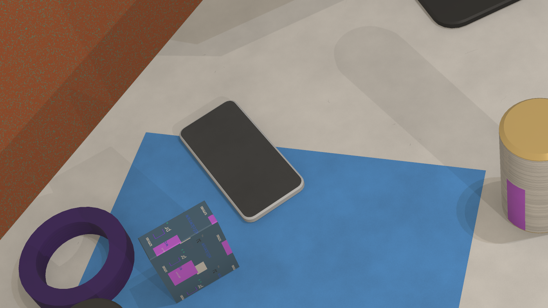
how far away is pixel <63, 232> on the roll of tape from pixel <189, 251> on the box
17.4cm
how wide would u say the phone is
7.3cm
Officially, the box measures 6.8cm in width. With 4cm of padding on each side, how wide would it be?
14.8cm
